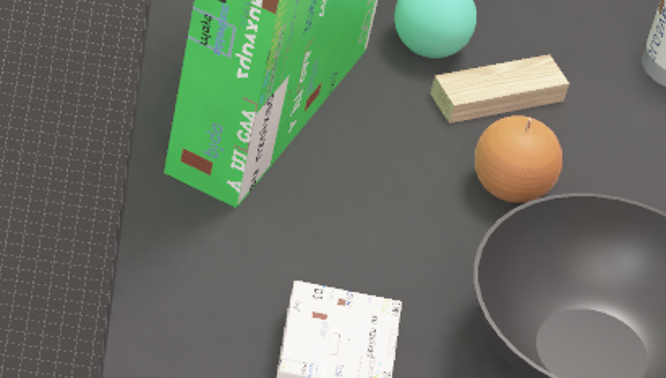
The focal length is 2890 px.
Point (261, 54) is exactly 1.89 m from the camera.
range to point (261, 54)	1.89 m.
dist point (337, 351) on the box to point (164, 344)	0.11 m.
